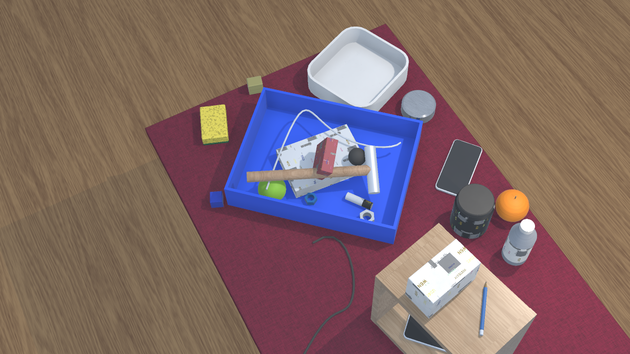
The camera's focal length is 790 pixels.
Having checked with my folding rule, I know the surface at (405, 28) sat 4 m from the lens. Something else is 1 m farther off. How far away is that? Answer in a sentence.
It works out to 5 m.
